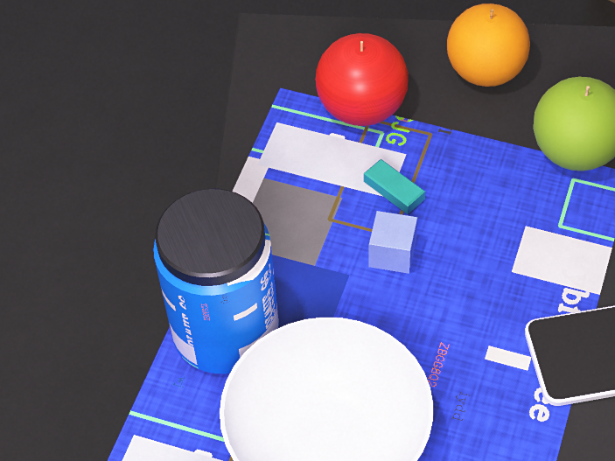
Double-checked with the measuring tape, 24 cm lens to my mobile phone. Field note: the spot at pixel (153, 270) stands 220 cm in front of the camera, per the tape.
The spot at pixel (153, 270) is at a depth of 220 cm.
